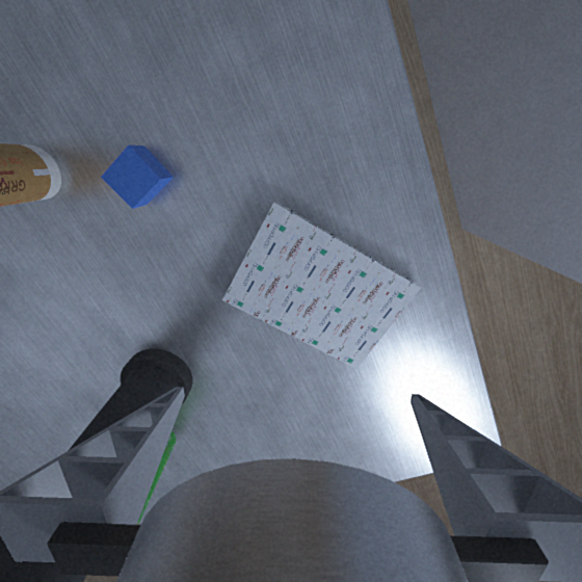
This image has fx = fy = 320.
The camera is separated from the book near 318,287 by 35 cm.
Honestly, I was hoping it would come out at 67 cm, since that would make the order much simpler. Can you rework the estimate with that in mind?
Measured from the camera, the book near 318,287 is 35 cm away.
